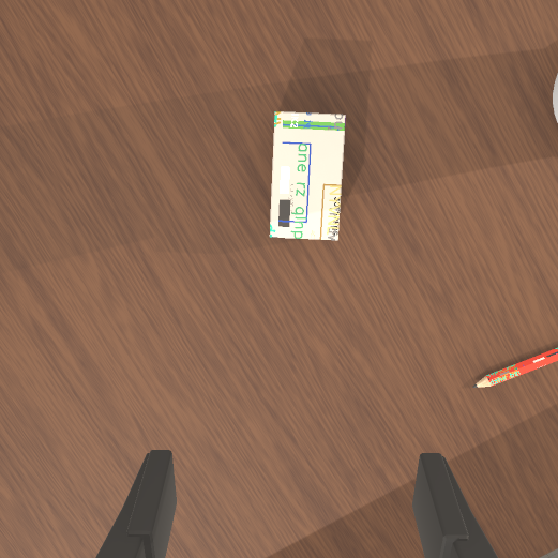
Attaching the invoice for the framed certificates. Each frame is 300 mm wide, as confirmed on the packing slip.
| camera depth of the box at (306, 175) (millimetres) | 387 |
